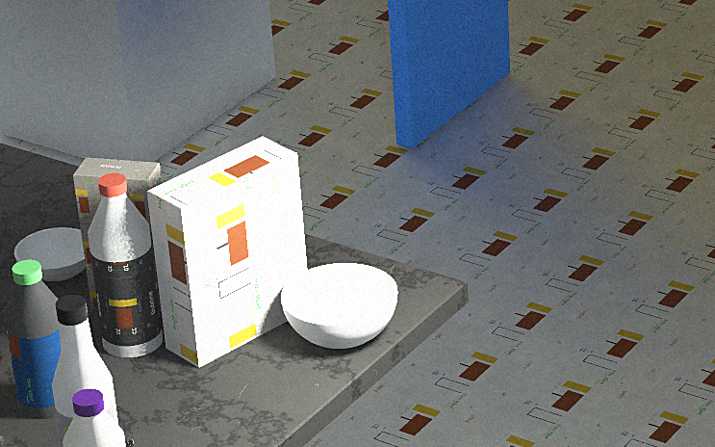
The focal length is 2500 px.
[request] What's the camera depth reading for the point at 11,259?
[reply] Around 2.96 metres.
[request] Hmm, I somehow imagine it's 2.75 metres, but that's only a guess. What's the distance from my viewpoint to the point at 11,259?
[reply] It's 2.96 metres away.
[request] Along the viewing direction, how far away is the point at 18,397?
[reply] The depth is 2.67 metres.
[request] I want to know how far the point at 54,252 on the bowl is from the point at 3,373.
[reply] Approximately 0.24 metres.
